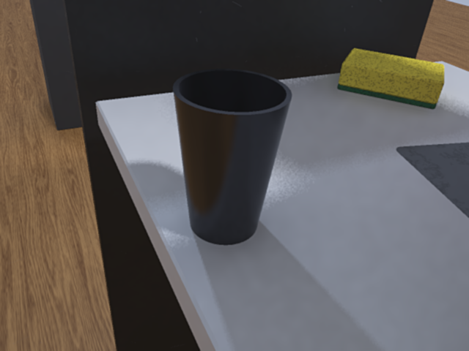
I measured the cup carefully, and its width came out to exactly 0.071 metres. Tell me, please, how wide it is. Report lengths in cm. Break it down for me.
Real size ≈ 7.1 cm (as stated)
Answer: 7.1 cm
